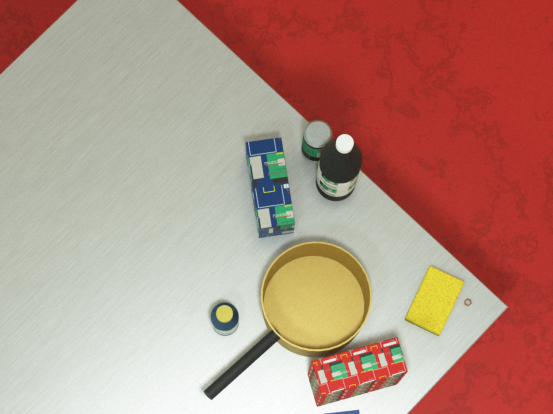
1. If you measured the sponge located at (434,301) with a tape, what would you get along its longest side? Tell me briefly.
The true length of the sponge located at (434,301), not its pixel size, is 0.11 meters.
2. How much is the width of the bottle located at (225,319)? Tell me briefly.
Edge to edge, the bottle located at (225,319) spans 0.05 meters.
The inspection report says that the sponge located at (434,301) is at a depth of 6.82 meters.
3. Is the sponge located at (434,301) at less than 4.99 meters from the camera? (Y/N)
N
